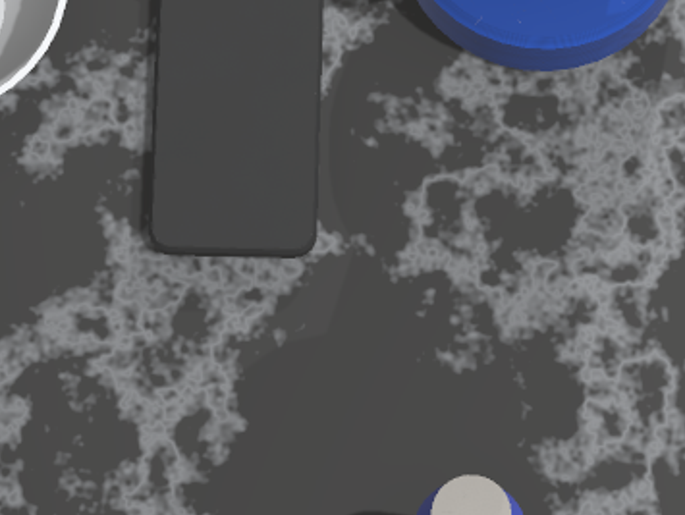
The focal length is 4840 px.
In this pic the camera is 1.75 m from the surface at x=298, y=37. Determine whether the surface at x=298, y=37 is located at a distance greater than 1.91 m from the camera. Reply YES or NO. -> NO
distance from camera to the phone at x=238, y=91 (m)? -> 1.74
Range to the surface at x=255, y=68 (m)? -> 1.75
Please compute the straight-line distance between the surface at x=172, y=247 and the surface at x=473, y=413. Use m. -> 0.12
